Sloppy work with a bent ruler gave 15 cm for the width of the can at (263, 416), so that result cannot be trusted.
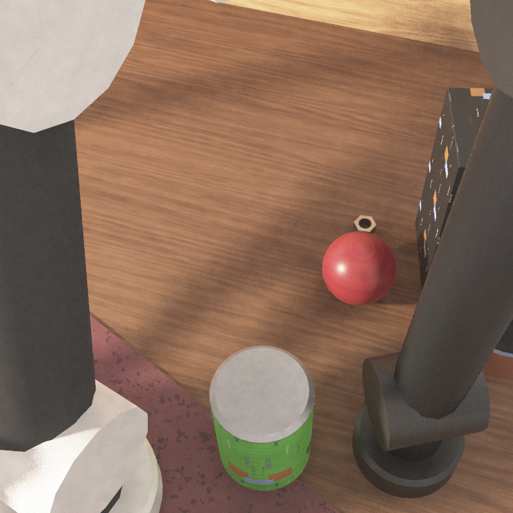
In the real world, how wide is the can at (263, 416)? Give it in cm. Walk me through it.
Distance from the camera ≈ 51.1 cm
Edges: (213, 418), (312, 418)
Size in pixels = 312 − 213 = 99 px
Focal length ≈ 750 px
Real size = distance from the camera × size in pixels / focal length = 51.1 × 99 / 750 = 6.7 cm
